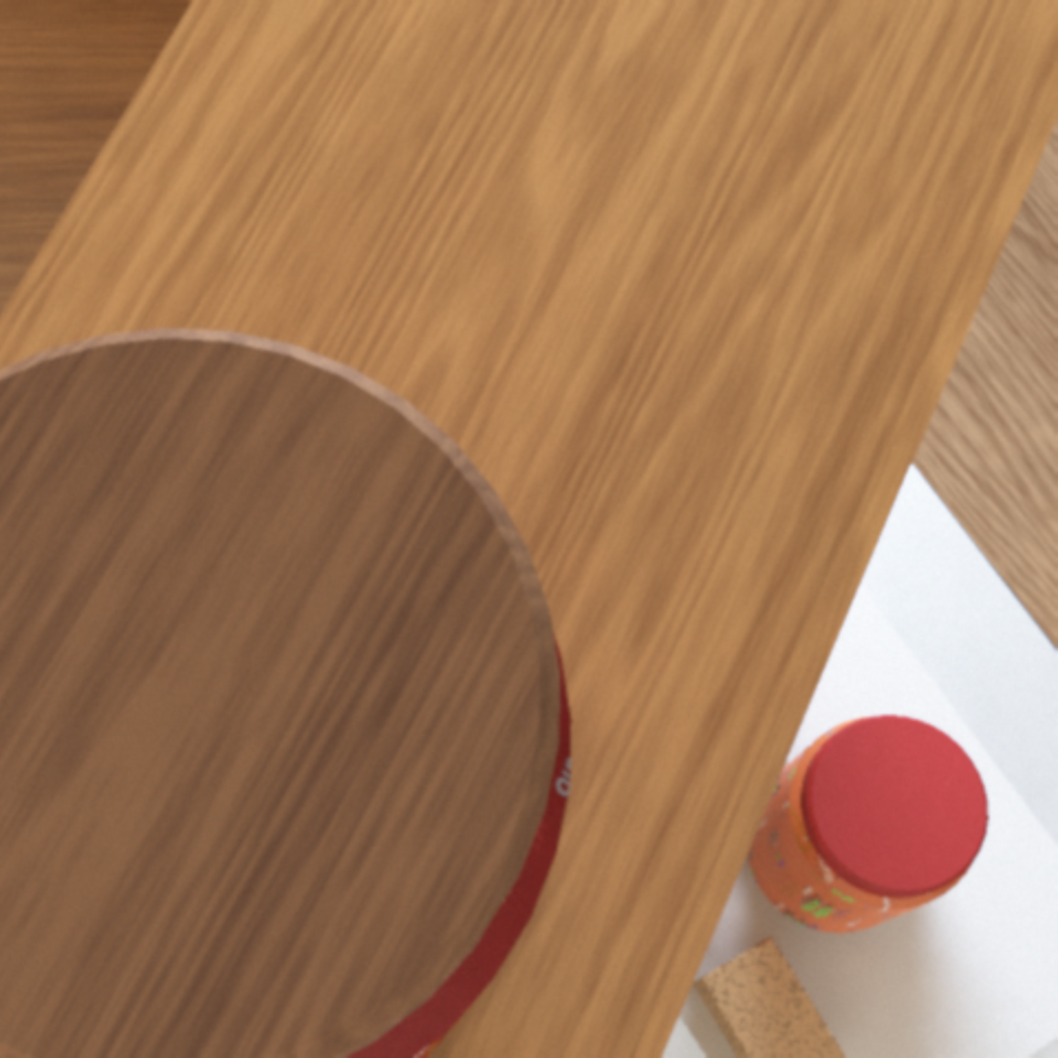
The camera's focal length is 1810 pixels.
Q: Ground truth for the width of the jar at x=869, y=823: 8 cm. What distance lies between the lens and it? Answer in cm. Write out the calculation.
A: Physical size = 8.0 cm (as stated)
Edge pixels: (827, 731), (903, 912)
Size in the image = √((903 - 827)² + (912 - 731)²) = 196 px
Depth = focal length · physical size / size in the image = 1810 · 8.0 / 196 = 73.9 cm
